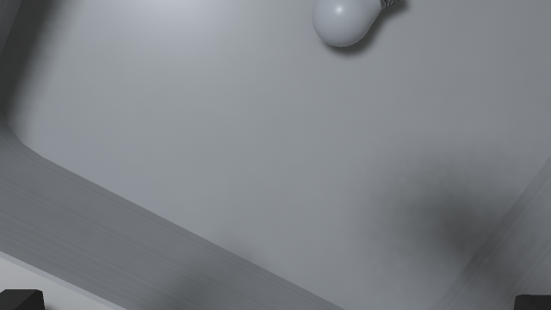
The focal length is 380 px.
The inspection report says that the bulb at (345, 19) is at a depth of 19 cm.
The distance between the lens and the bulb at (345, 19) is 19 cm.
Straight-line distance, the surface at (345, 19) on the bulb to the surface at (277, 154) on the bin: 8.9 cm.
